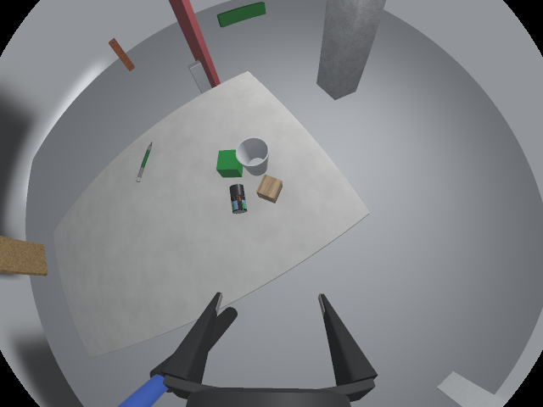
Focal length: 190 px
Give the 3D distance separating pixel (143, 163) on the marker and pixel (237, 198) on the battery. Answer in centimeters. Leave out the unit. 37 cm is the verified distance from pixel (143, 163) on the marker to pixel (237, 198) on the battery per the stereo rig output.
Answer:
37
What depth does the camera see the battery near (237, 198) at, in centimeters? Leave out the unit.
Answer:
44.5
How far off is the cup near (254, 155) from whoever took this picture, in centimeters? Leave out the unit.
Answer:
49
